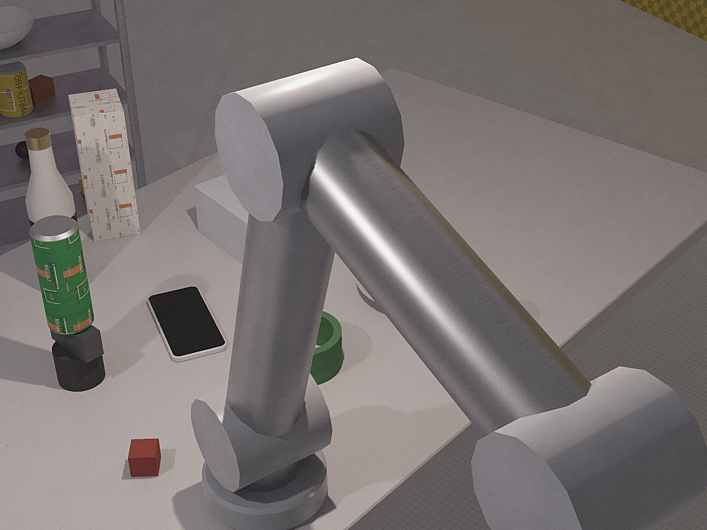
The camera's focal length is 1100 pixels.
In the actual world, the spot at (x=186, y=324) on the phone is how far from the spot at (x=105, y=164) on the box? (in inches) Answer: 11.2 inches
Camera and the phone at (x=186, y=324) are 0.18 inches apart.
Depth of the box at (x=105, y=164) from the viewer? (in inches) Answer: 60.2 inches
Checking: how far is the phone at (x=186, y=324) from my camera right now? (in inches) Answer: About 55.3 inches, going by the photo. Is 0.18 inches a typo?
